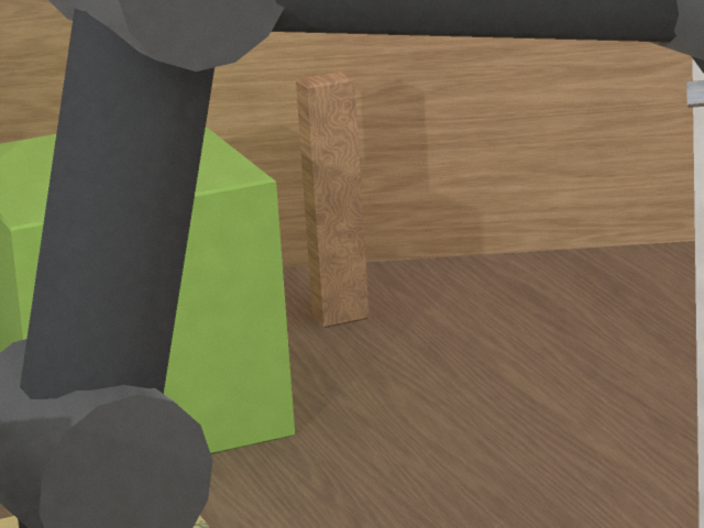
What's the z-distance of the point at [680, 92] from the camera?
~4.3 m.
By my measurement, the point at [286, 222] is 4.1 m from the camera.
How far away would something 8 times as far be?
32.8 m.
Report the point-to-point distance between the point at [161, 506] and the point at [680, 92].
~2.8 m.
